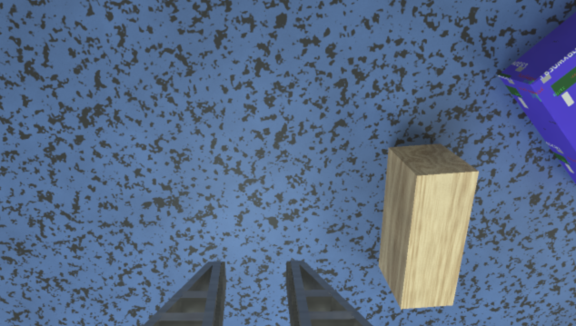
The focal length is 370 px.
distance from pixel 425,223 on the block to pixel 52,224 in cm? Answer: 27.4
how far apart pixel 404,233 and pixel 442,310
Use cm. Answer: 13.9
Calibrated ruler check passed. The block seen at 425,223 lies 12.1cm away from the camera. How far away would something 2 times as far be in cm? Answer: 24.2
